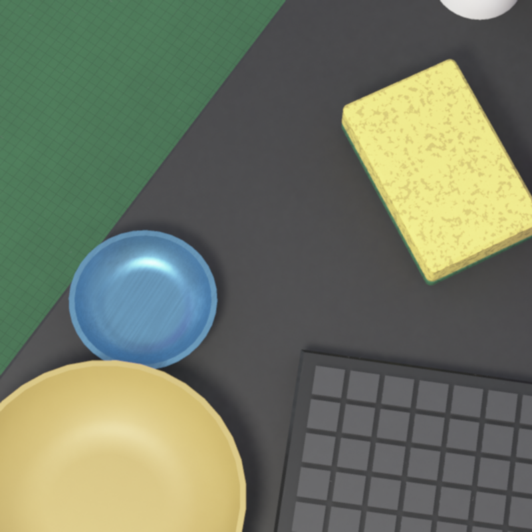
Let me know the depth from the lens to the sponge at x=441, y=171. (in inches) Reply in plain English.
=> About 45.6 inches from the camera.
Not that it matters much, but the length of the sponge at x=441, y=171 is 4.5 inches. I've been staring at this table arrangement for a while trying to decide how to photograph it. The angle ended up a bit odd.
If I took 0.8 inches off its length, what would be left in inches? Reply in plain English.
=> That comes to 3.7 inches.
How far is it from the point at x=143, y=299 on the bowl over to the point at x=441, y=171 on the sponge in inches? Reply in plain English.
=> I get 7.1 inches.
